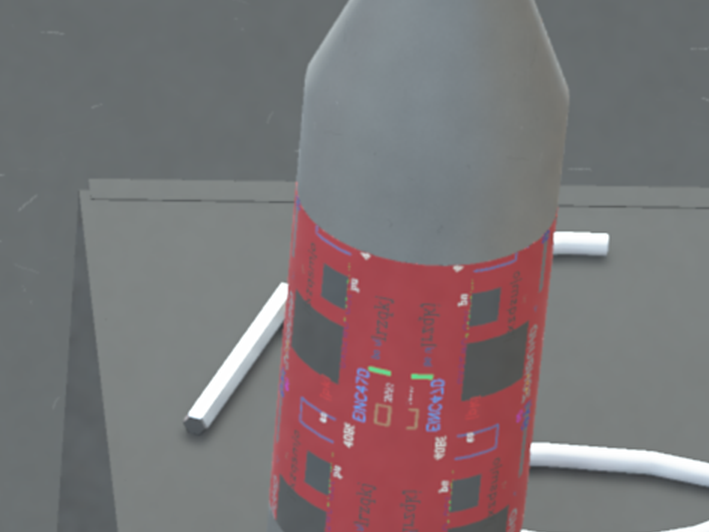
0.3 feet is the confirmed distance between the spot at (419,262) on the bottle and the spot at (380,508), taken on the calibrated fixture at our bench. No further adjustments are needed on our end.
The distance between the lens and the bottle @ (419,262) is 6.7 feet.
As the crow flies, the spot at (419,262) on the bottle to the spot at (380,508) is 0.3 feet.
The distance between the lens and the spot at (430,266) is 6.7 feet.
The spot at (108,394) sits 7.4 feet from the camera.
